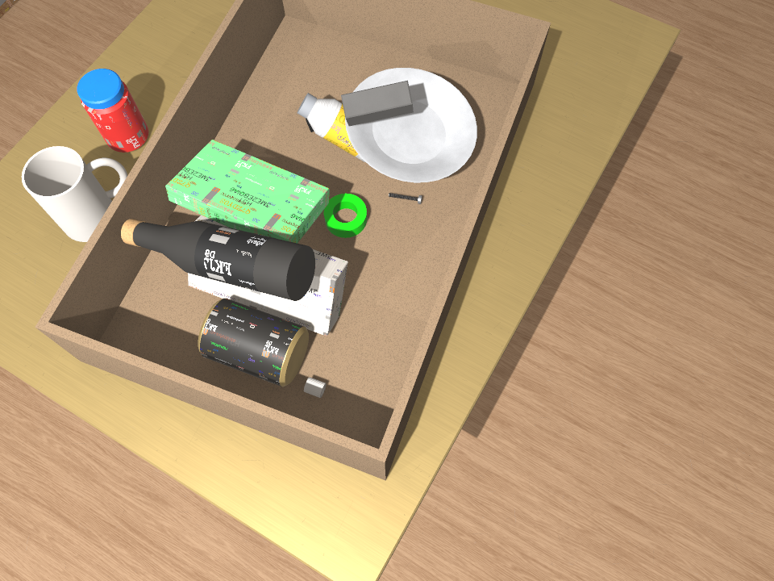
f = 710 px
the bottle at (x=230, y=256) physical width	0.057m.
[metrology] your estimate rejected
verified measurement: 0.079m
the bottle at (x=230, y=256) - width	0.079m.
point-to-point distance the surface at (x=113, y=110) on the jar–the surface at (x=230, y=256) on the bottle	0.427m.
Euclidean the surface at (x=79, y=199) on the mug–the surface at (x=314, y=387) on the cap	0.501m.
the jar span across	0.08m.
